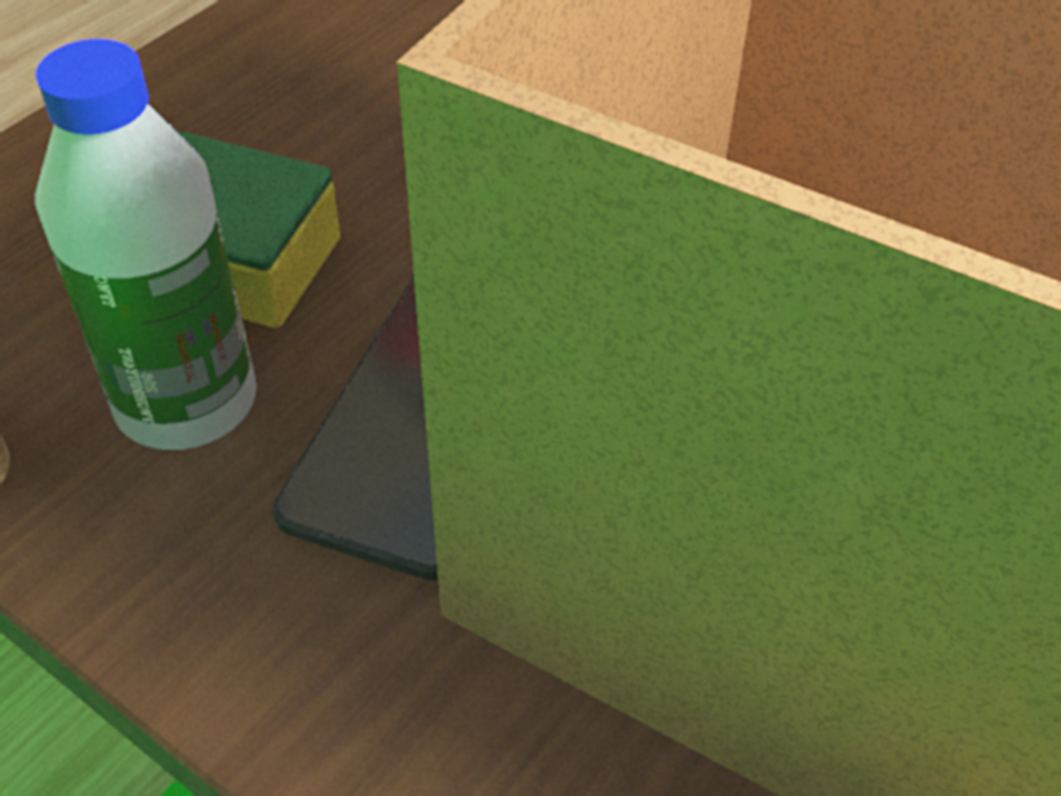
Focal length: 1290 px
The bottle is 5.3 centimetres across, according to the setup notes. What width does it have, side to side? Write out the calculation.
Real span ≈ 5.3 cm (from the question)
No estimate is needed, so the answer is 5.3 cm.
